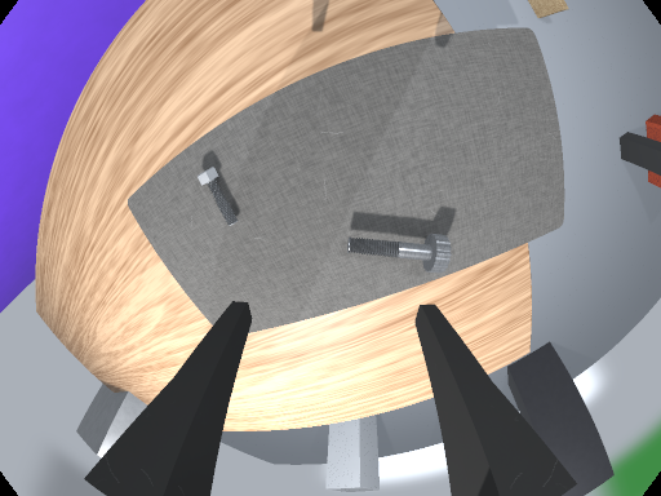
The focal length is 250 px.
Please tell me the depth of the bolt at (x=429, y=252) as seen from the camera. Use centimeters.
22.3 centimeters
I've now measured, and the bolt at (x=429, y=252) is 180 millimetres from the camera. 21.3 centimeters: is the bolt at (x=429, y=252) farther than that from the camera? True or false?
False
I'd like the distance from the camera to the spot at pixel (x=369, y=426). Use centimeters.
137.4 centimeters
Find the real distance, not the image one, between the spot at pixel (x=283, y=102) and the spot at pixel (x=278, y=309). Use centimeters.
18.9 centimeters
